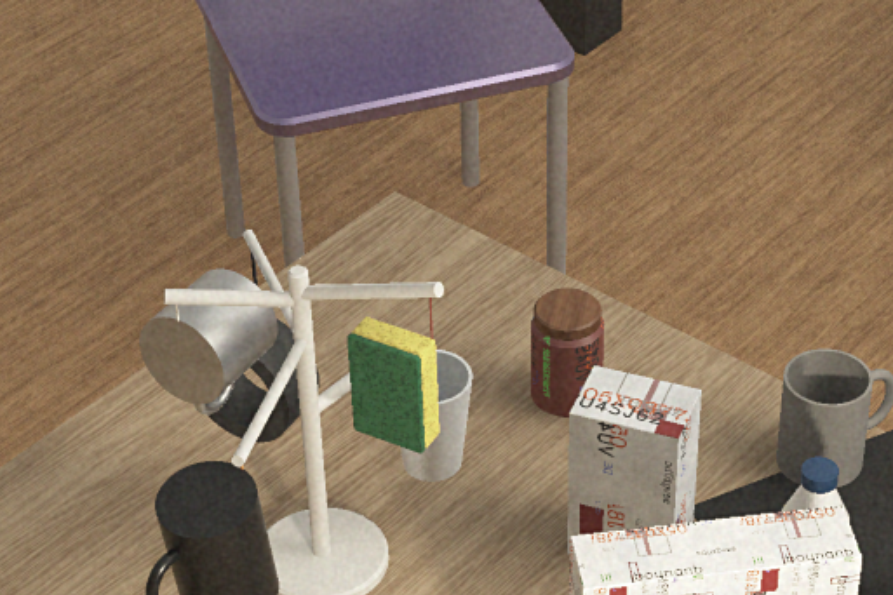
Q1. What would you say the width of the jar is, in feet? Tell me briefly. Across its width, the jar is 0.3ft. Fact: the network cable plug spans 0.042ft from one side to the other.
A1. Using the given value, 0.3ft.

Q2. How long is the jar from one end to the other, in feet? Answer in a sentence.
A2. It's 0.5ft long.

